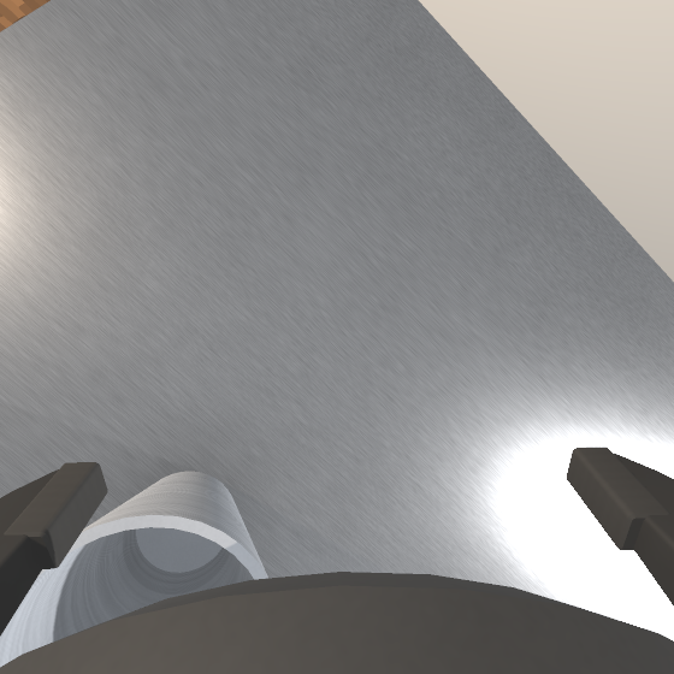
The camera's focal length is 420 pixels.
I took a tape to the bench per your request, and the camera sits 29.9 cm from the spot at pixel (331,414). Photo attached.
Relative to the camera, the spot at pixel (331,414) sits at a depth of 29.9 cm.
